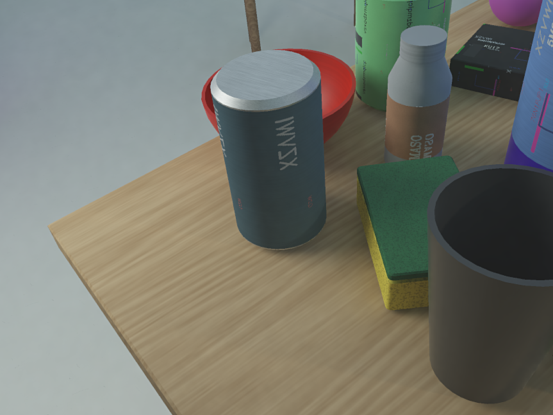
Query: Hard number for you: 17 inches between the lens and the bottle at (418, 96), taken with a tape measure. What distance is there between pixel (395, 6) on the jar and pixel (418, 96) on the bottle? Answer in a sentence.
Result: A straight line from pixel (395, 6) on the jar to pixel (418, 96) on the bottle would be 3.8 inches long.
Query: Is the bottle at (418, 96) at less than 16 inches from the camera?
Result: No
